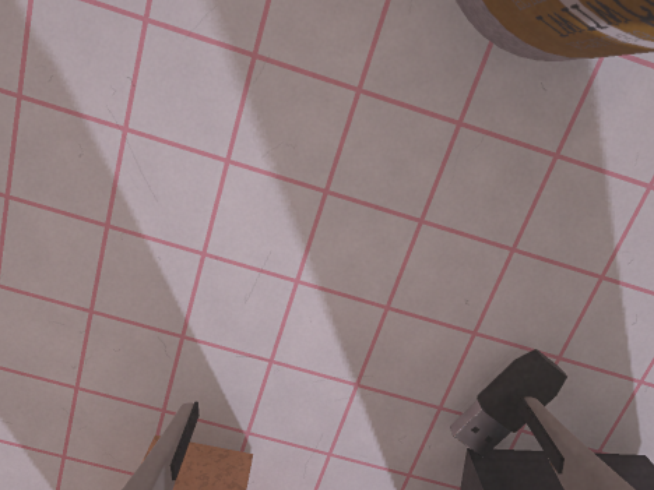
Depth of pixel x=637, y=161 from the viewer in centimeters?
12.1
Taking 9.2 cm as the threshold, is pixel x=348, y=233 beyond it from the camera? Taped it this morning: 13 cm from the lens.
Yes
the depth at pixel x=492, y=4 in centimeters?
9.6
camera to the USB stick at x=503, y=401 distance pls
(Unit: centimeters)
13.7
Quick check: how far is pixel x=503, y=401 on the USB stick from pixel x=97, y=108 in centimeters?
13.3
